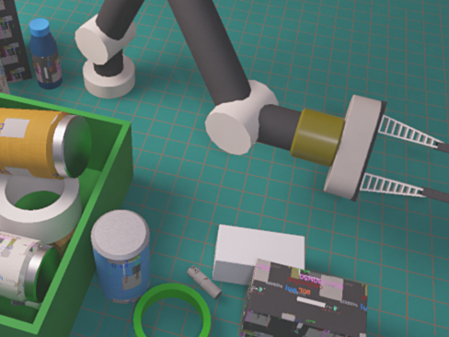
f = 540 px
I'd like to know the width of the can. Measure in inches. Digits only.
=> 2.5
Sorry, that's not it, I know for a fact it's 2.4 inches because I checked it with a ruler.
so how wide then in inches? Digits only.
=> 2.4
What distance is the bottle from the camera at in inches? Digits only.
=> 33.5
